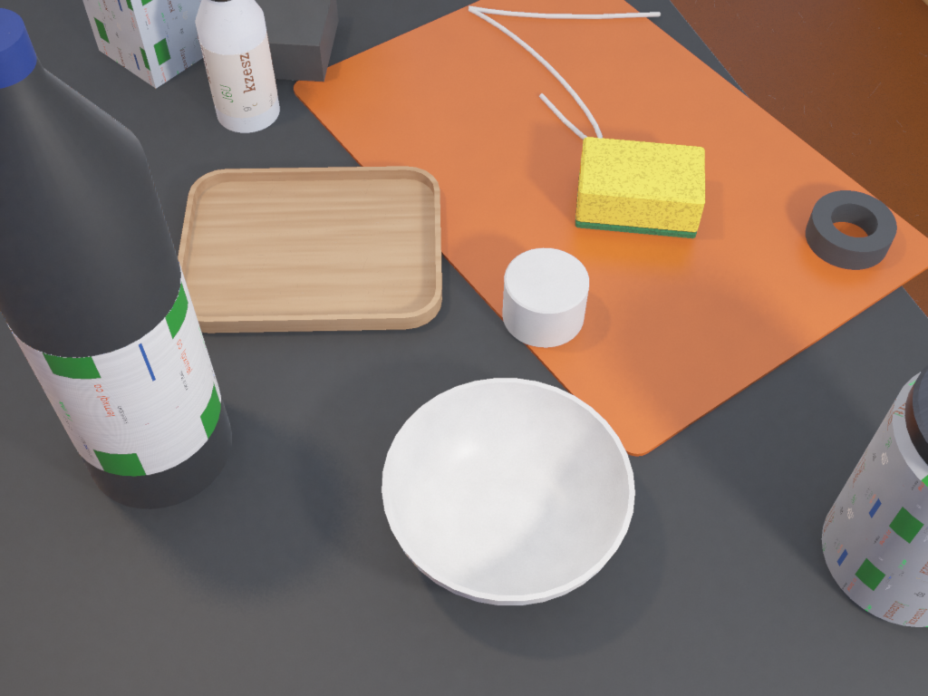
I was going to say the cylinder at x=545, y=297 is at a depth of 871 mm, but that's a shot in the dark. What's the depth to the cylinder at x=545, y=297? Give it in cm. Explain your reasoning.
Actual size: about 5.2 cm
Edges: (504, 295), (586, 300)
Size in pixels = sqrt((586 - 504)^2 + (300 - 295)^2) = 82 px
Focal length: about 1090 px
Depth = focal length * actual size / size in pixels = 1090 * 5.2 / 82 = 69.1 cm
